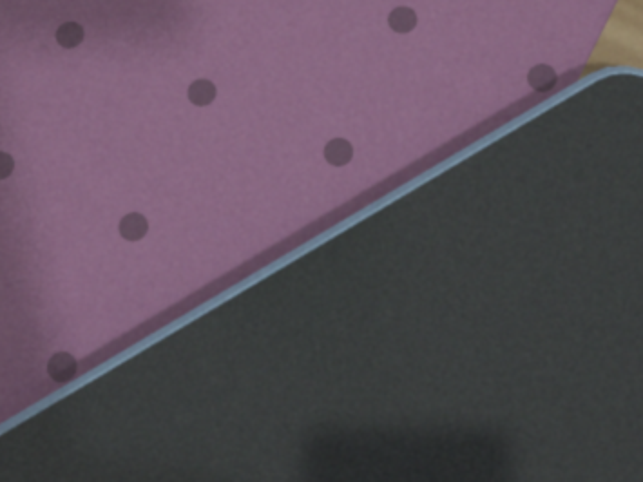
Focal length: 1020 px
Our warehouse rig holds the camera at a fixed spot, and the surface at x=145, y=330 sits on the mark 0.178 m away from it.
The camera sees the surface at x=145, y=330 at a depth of 0.178 m.
